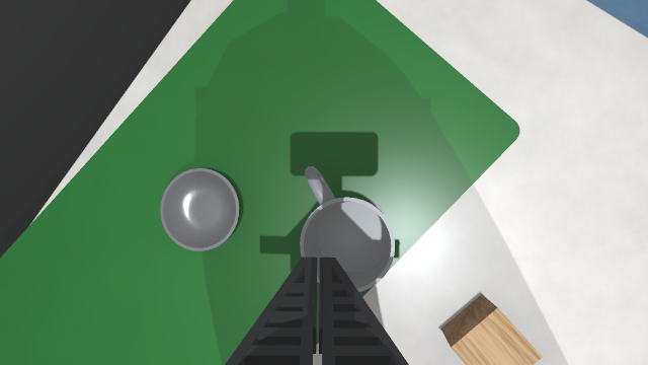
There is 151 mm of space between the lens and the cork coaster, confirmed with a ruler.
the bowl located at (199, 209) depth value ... 414 mm.
